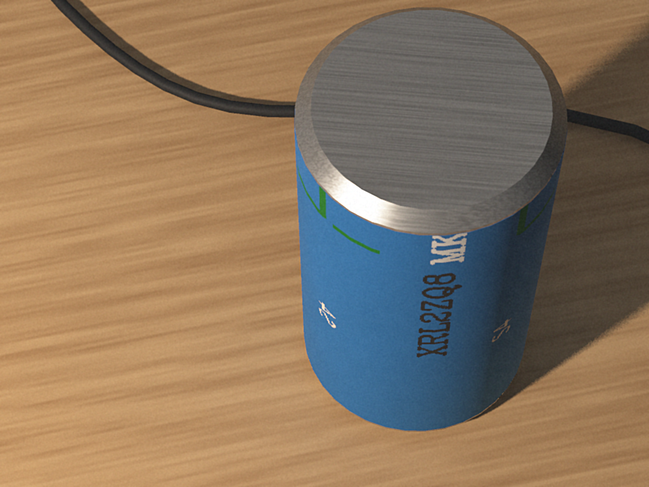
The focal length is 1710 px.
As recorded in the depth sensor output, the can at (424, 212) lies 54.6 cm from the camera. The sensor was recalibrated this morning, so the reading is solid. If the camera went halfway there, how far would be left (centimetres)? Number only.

27.3

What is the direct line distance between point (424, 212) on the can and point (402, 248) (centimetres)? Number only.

1.8

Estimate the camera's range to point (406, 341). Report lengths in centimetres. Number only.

61.5

